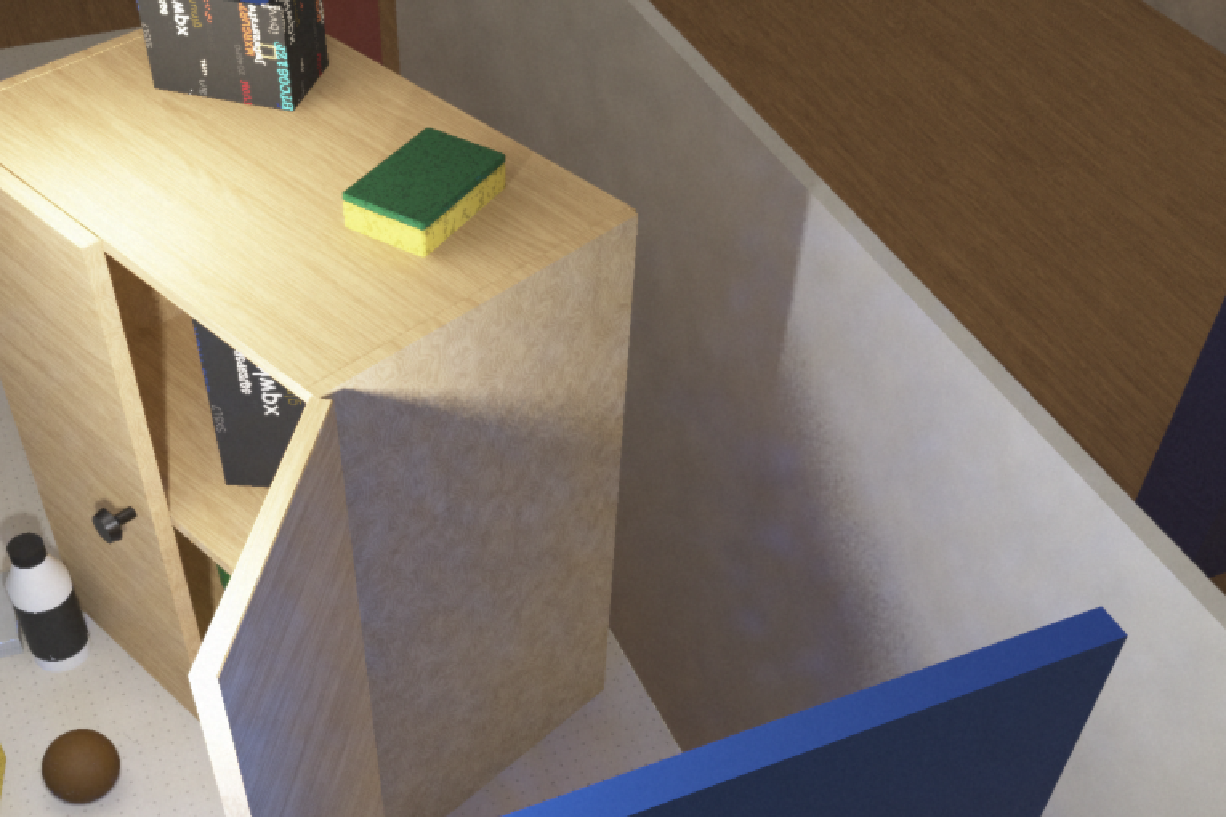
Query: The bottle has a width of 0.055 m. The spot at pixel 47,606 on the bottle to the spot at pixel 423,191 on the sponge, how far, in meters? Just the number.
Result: 0.639
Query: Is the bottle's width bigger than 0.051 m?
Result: yes
